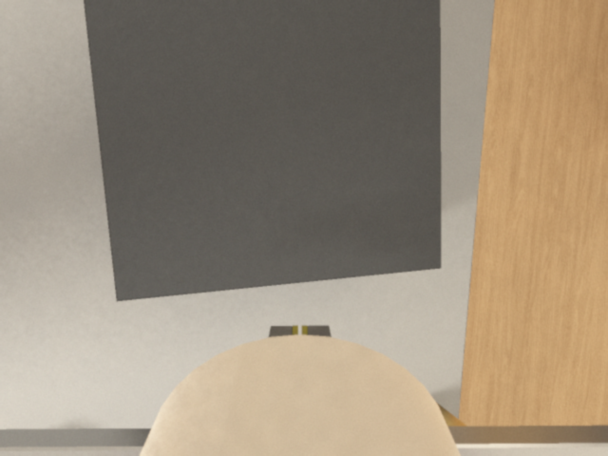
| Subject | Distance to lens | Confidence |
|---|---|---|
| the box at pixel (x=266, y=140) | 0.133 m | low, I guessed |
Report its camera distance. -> 0.177 m.
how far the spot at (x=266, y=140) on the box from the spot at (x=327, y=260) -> 0.057 m.
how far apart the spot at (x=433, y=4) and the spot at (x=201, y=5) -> 0.095 m.
